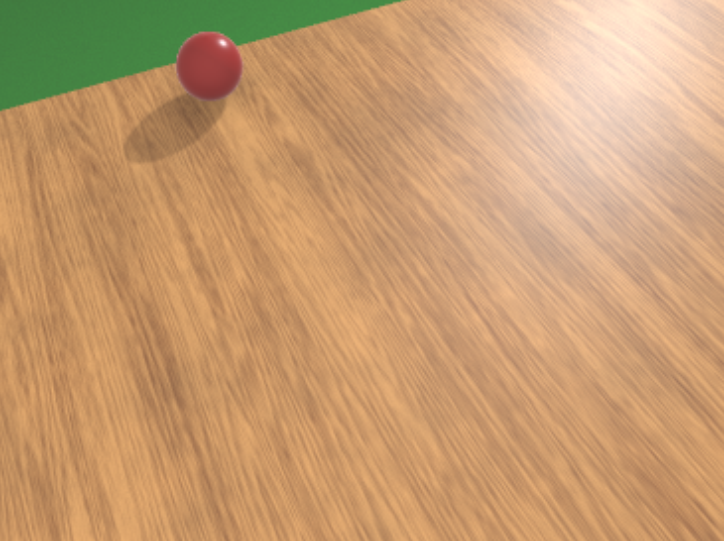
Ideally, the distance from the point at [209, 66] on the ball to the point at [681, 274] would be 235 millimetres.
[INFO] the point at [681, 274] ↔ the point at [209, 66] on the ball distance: 266 millimetres
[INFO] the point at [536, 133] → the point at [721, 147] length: 95 millimetres
